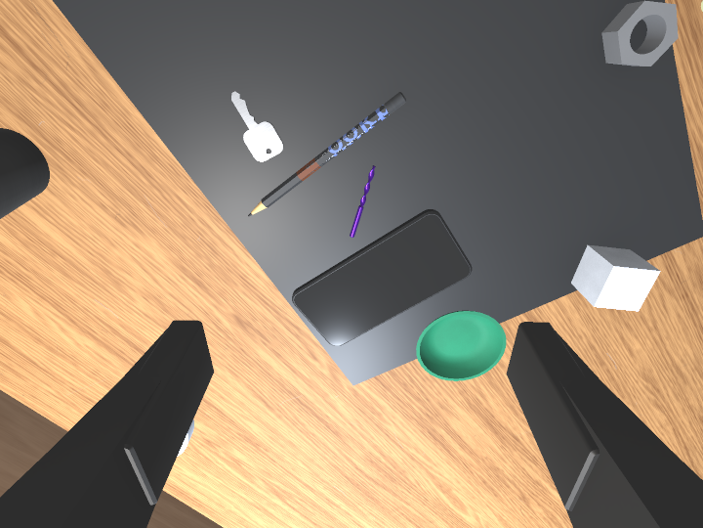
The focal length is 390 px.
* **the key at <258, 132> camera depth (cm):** 27.1
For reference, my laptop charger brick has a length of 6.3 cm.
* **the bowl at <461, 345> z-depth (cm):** 35.8
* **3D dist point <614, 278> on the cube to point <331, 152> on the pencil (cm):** 22.5
